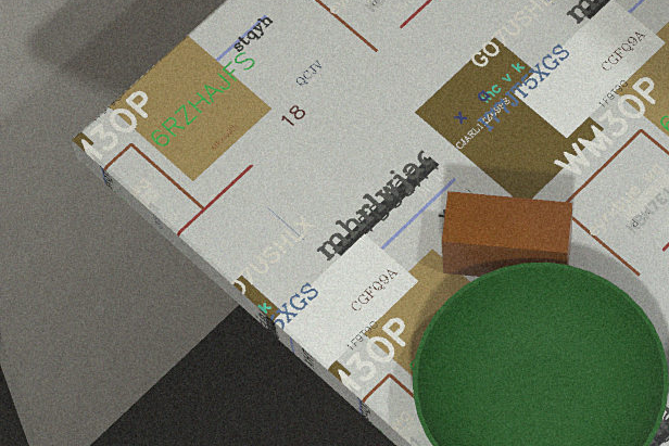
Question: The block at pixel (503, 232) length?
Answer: About 8 cm.

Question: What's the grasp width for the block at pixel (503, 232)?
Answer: About 4 cm.

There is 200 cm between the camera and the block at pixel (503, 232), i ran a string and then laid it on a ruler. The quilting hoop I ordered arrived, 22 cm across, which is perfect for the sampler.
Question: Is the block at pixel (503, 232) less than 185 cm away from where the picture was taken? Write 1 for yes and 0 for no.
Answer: 0

